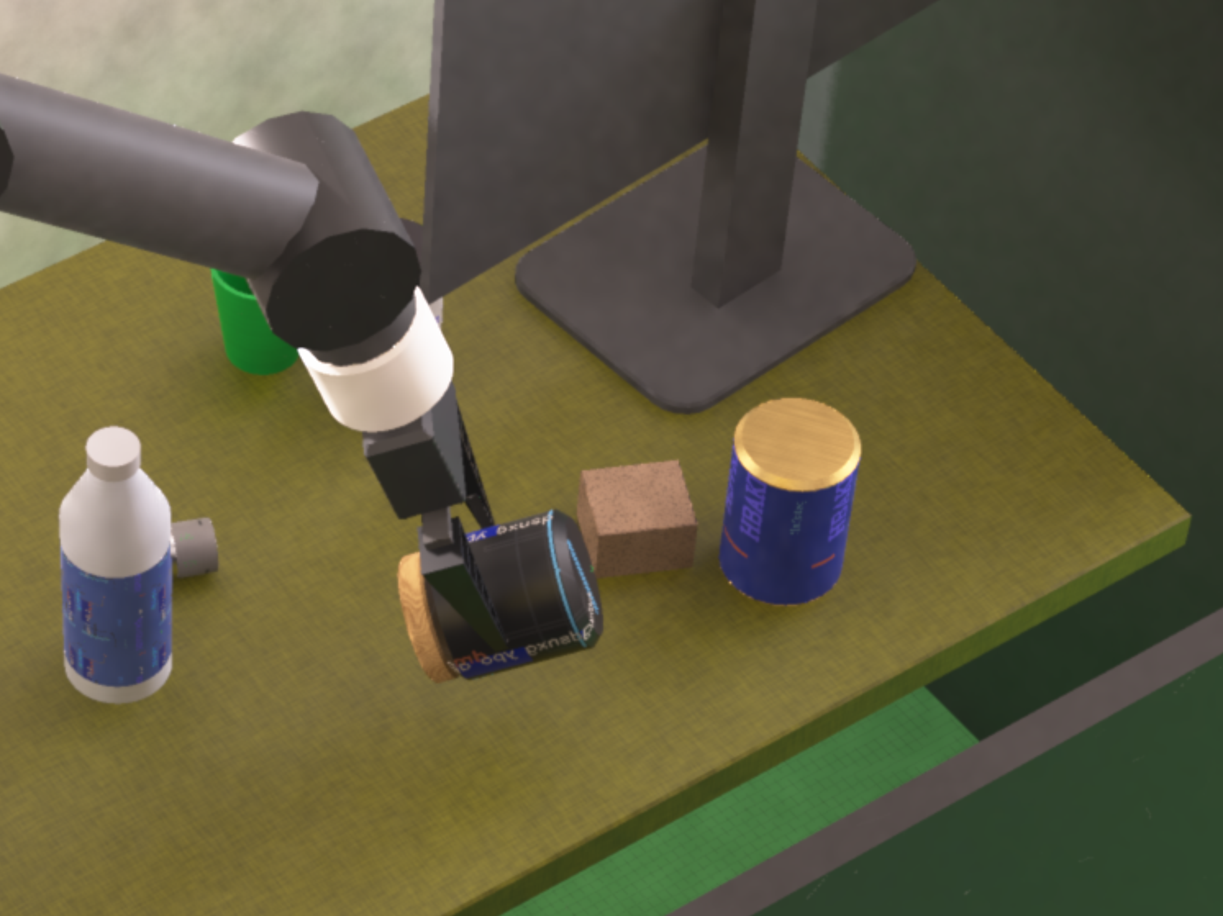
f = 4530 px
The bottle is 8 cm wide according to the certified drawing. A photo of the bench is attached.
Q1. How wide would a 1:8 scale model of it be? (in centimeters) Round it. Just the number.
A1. 1

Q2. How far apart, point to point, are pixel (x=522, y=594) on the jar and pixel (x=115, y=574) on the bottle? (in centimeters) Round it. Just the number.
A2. 30

